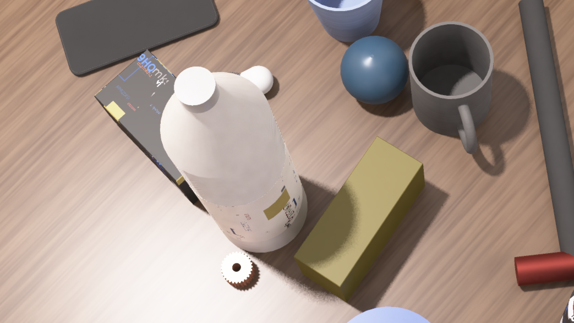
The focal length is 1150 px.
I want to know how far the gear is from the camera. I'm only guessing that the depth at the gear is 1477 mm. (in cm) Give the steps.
Physical size ≈ 2.9 cm
Edge pixels: (224, 278), (251, 261)
Apparent size = √((251 - 224)² + (278 - 261)²) = 32 px
Distance from the camera = focal length × physical size / apparent size = 1150 × 2.9 / 32 = 104.2 cm
